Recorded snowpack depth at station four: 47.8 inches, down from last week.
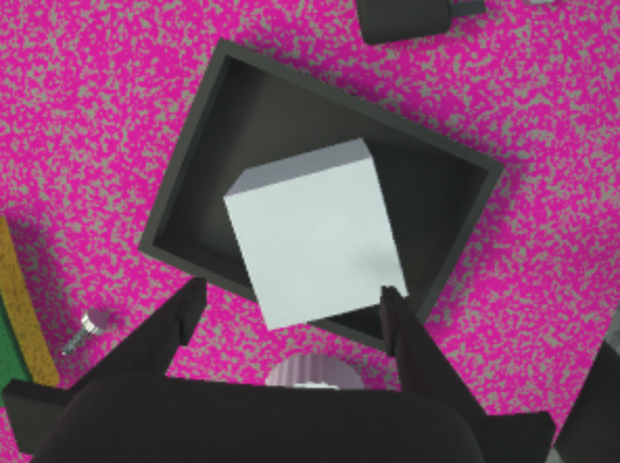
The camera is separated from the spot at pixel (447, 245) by 9.7 inches.
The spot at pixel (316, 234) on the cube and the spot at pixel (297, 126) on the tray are 2.6 inches apart.
